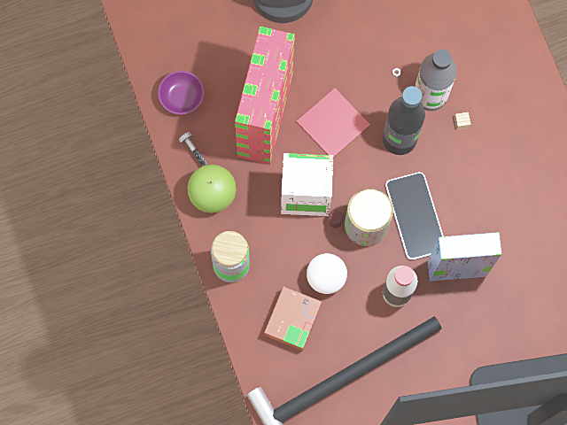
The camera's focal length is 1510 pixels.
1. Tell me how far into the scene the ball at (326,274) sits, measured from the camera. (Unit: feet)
8.1 feet
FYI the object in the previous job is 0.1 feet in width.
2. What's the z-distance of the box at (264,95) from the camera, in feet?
7.9 feet
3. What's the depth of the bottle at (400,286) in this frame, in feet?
7.9 feet
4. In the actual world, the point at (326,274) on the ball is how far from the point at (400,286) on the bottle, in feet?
0.4 feet
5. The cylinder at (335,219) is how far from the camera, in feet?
8.3 feet
